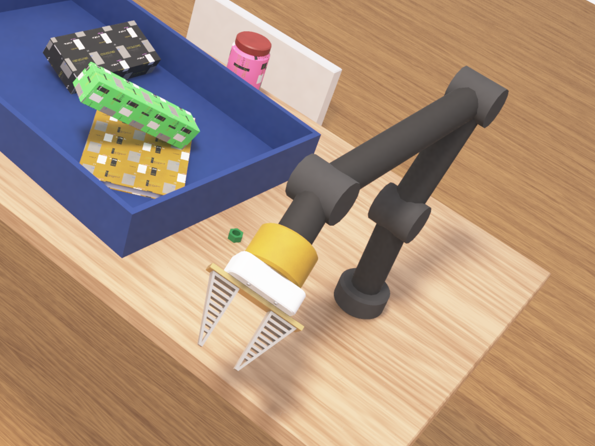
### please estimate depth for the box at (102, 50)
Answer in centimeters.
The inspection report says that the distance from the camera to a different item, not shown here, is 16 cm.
143.5

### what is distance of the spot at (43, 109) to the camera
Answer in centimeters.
134.8

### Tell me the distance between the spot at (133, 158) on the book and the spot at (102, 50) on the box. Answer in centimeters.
24.5

